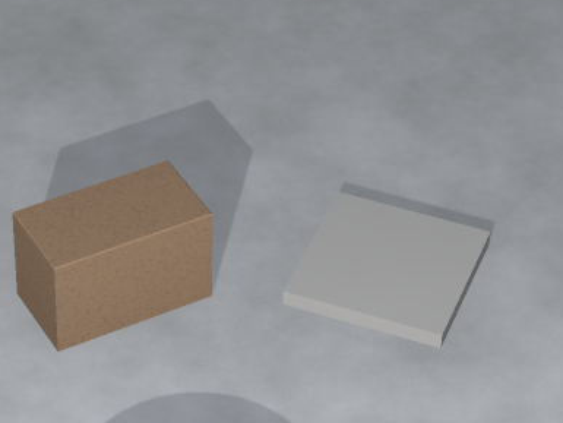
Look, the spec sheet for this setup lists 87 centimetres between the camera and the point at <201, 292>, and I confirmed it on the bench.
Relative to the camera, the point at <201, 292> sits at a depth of 87 centimetres.
